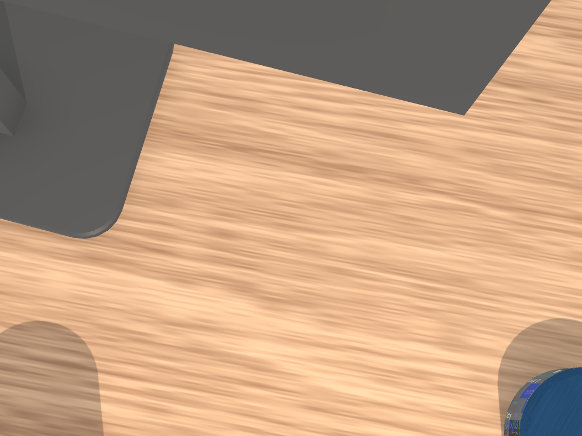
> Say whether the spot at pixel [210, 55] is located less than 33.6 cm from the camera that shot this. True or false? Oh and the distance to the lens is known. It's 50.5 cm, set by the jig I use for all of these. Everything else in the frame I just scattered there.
false
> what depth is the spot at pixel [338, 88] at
about 50.4 cm
